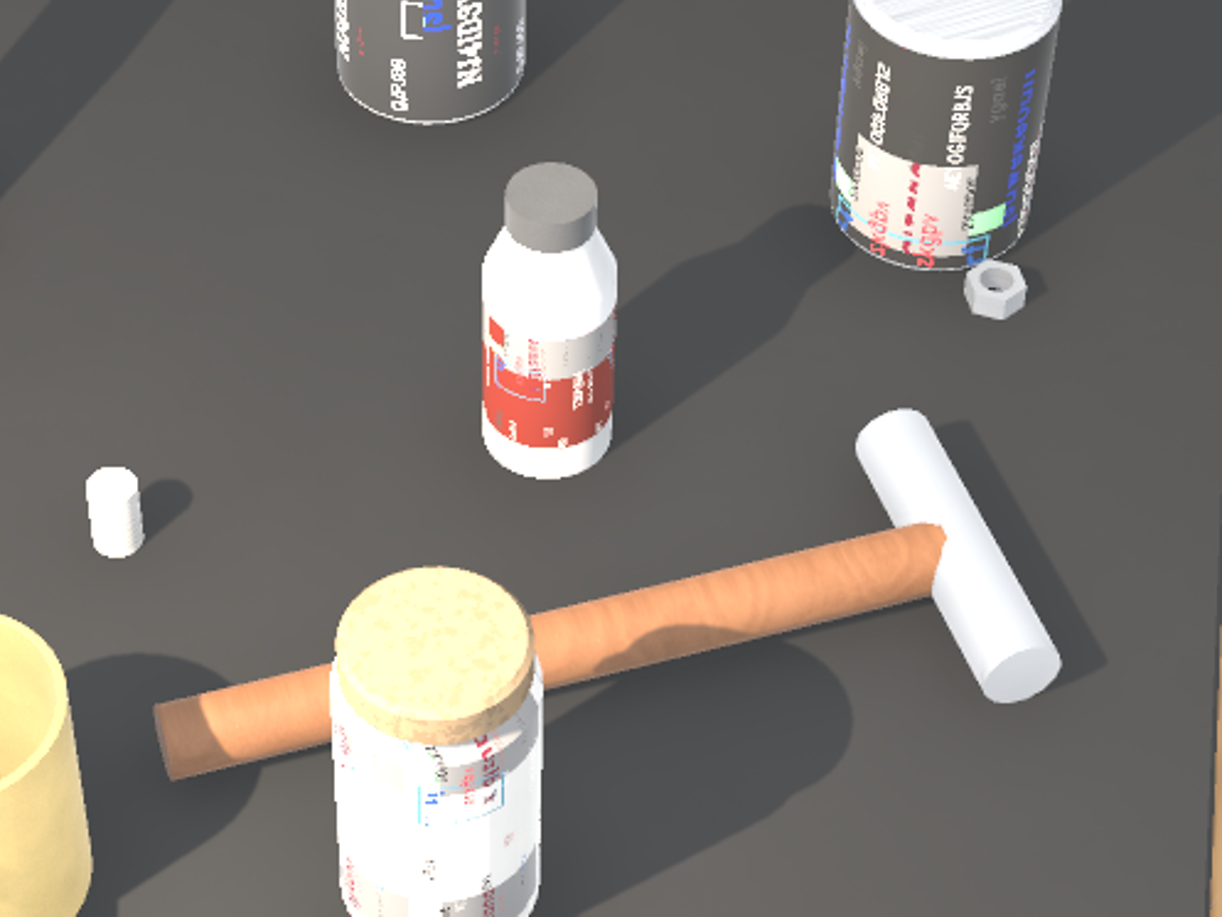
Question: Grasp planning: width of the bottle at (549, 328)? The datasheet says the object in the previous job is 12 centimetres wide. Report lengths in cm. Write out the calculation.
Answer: Depth ≈ 106.8 cm
Edges: (483, 320), (615, 320)
Size in pixels = 615 - 483 = 132 px
Focal length ≈ 3190 px
Physical size = depth * size in pixels / focal length = 106.8 * 132 / 3190 = 4.4 cm
